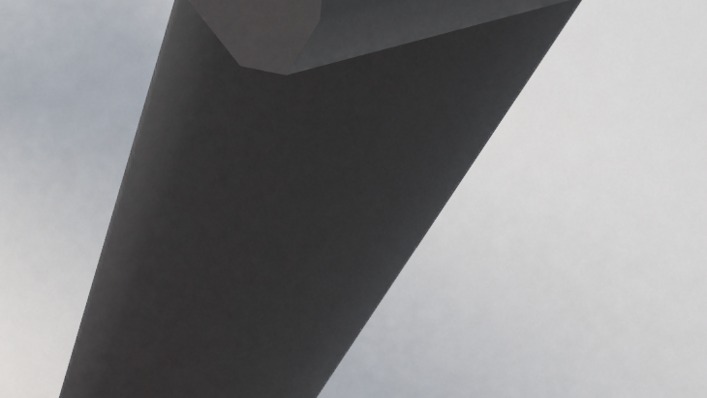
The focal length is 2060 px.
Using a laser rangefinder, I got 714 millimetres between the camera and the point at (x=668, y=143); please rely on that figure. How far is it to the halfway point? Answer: 357 millimetres.
